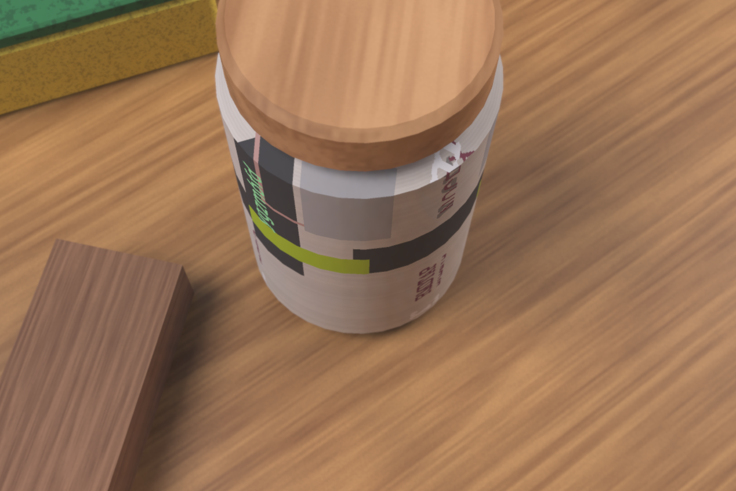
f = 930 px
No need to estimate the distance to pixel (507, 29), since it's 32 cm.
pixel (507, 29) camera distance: 32 cm.
